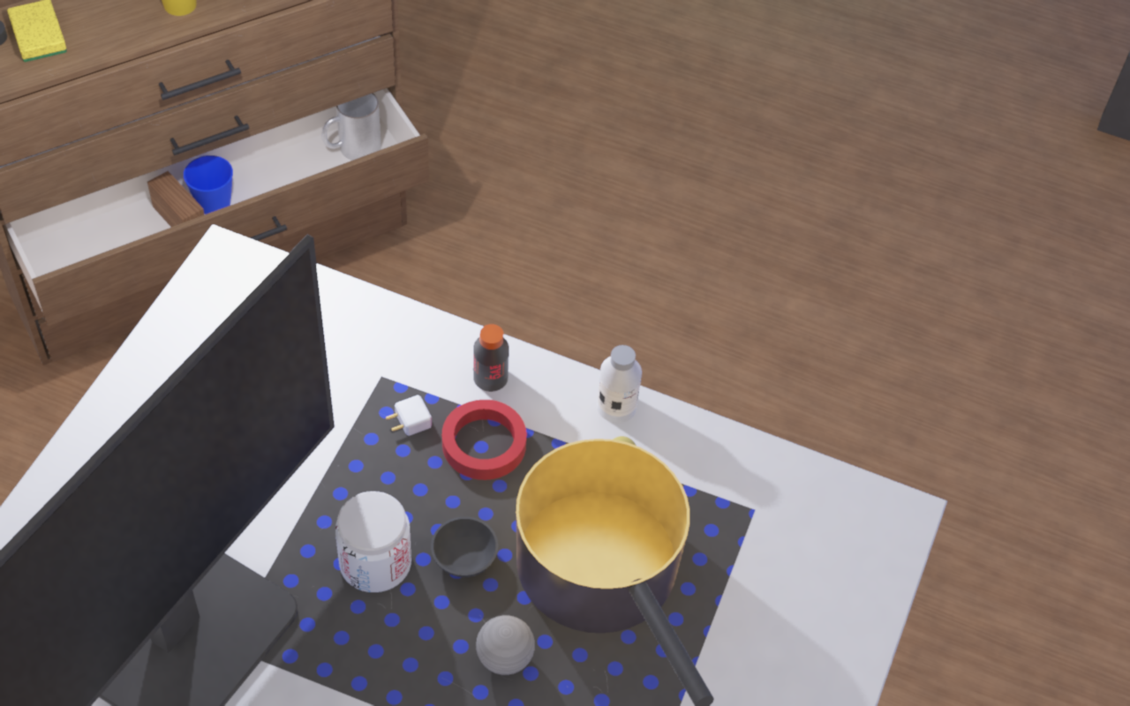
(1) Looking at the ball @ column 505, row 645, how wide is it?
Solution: approx. 0.06 metres
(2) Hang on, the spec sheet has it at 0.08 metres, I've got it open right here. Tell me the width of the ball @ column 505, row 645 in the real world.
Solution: 0.08 metres
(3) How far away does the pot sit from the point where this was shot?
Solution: approx. 2.51 metres
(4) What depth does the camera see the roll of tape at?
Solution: approx. 2.55 metres
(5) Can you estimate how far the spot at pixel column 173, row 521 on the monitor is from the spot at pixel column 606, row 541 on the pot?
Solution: approx. 0.67 metres
